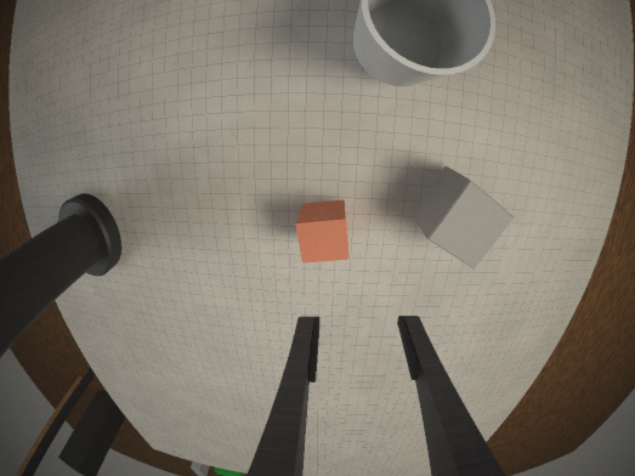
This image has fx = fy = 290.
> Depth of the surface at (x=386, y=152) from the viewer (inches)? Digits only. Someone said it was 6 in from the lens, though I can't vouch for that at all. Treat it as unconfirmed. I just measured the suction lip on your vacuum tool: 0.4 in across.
8.1
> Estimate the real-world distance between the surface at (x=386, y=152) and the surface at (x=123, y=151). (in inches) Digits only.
9
